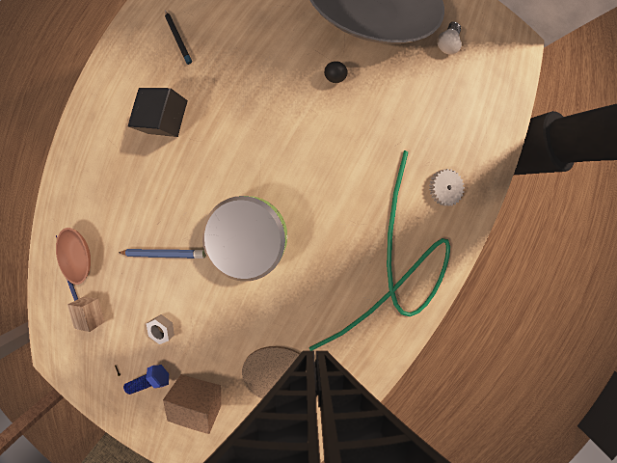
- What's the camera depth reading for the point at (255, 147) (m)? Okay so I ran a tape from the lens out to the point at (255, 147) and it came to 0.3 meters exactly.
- 0.3 meters
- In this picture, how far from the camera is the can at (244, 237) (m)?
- 0.27 meters
